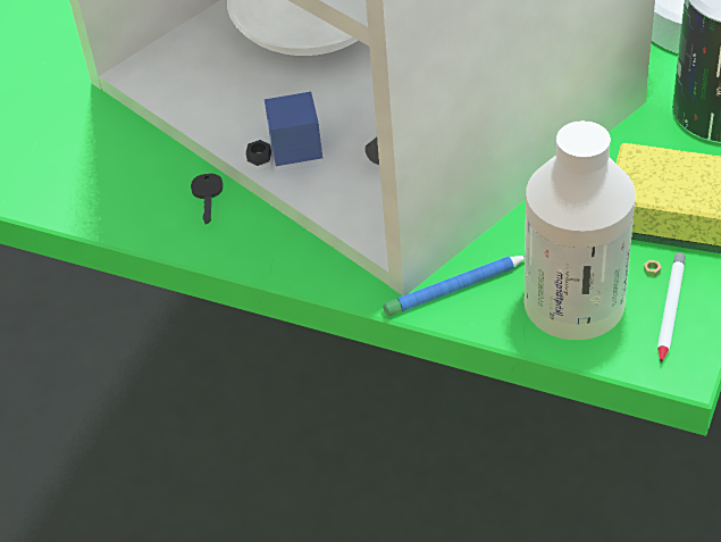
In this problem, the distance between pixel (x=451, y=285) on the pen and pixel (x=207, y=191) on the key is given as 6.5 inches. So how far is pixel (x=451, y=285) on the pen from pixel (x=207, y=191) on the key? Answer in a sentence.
The distance from pixel (x=451, y=285) on the pen to pixel (x=207, y=191) on the key is 6.5 inches.
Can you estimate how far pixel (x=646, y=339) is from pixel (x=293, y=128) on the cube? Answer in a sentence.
Measured in 3D, the distance from pixel (x=293, y=128) on the cube to pixel (x=646, y=339) is 9.2 inches.
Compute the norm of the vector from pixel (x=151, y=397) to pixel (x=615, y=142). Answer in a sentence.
The distance from pixel (x=151, y=397) to pixel (x=615, y=142) is 27 inches.
